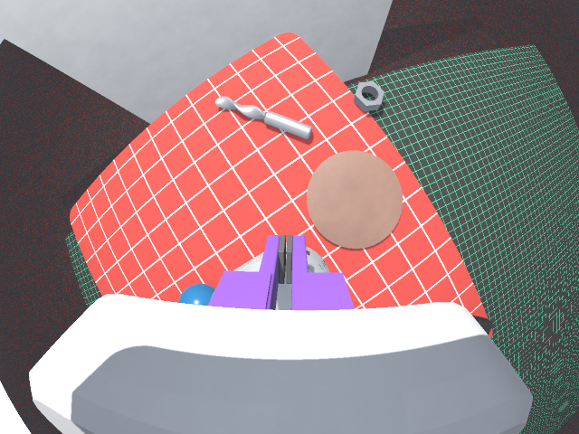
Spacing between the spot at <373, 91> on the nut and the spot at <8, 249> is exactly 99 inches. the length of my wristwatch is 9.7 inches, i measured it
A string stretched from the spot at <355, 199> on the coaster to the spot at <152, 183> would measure 8.1 inches.
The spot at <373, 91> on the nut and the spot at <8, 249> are 99 inches apart.
